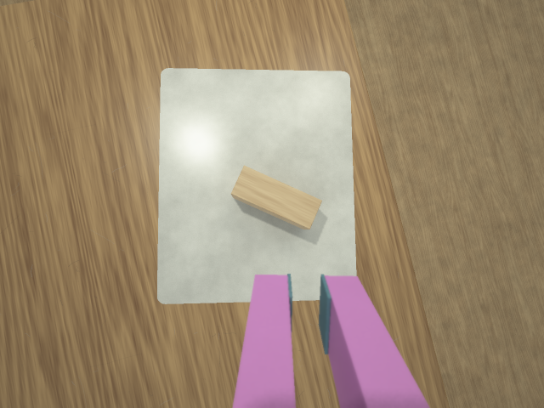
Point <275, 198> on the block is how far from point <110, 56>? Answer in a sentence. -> They're about 29 cm apart.
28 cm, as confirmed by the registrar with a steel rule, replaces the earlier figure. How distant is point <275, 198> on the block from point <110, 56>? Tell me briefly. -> Straight line: 28 cm.
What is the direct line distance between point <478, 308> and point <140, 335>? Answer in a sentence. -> I get 120.8 cm.
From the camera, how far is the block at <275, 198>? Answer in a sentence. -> It's 34.8 cm away.
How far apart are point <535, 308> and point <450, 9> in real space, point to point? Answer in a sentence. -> It comes to 117.1 cm.
